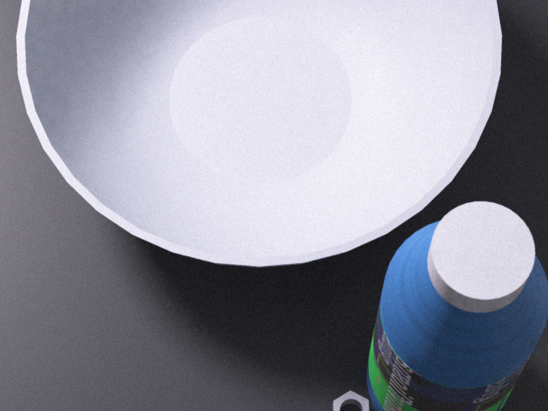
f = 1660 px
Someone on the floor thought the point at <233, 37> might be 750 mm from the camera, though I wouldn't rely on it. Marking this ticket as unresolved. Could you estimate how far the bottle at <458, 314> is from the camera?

492 mm

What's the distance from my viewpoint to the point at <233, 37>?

657 mm

